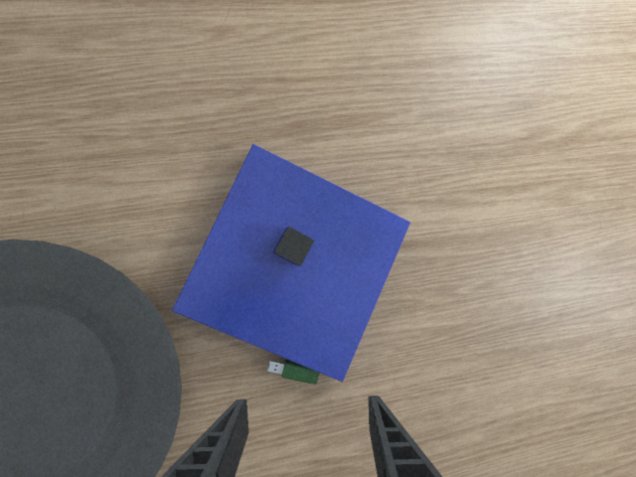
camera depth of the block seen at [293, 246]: 294 millimetres
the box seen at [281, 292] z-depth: 313 millimetres
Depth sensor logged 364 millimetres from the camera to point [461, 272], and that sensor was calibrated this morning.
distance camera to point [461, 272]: 364 millimetres
